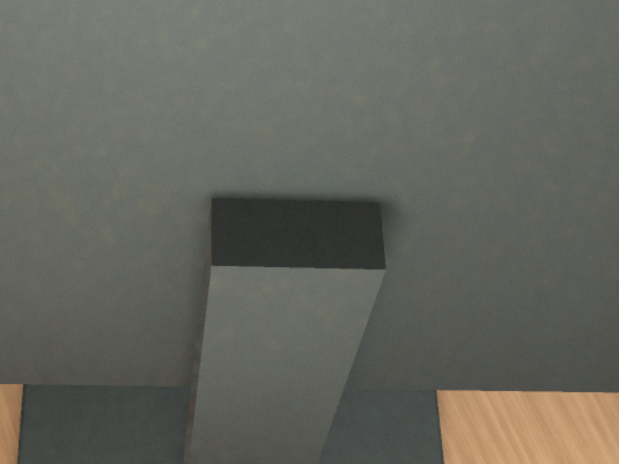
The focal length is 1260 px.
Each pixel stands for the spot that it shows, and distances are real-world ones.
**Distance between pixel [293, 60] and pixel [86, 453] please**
It comes to 0.346 meters.

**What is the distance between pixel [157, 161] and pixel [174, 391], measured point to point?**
approx 0.293 meters

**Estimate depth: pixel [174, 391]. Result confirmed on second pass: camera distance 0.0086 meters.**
About 0.659 meters, going by the photo. Is 0.0086 meters a typo?

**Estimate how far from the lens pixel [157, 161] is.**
Close to 0.387 meters.

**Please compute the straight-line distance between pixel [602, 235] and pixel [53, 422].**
Somewhere around 0.323 meters.

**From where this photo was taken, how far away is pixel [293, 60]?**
Depth: 0.349 meters.

